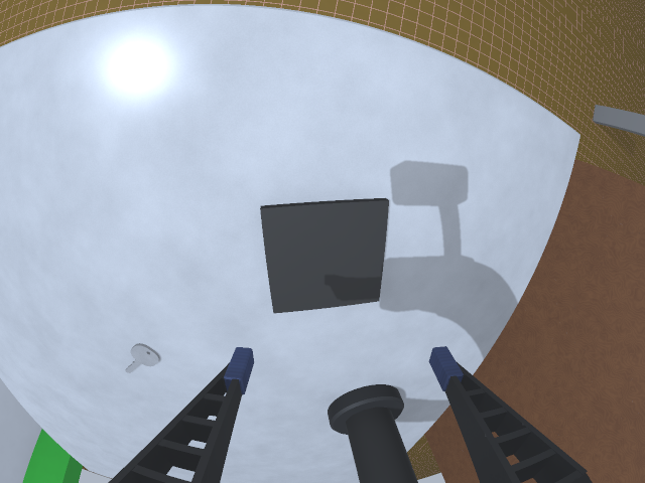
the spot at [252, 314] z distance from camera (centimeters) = 20.7
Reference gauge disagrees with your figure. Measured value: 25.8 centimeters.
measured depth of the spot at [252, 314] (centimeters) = 25.8
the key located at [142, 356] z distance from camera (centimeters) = 26
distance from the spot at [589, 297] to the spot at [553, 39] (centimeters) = 163.8
